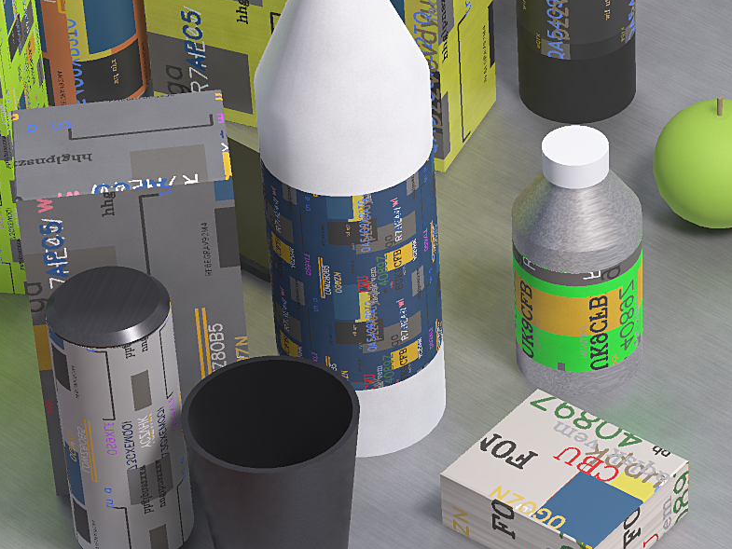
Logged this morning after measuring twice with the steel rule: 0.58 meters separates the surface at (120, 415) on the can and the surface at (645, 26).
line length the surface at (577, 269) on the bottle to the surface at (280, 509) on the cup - 0.24 meters
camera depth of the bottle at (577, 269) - 2.03 meters
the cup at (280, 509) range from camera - 1.9 meters
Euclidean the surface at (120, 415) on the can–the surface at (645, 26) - 0.58 meters
